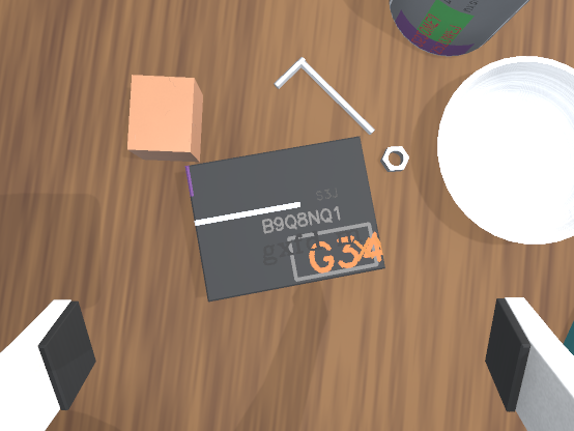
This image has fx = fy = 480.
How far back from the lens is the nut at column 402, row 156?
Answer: 259 mm
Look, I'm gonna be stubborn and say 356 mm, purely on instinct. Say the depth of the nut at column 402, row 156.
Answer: 259 mm
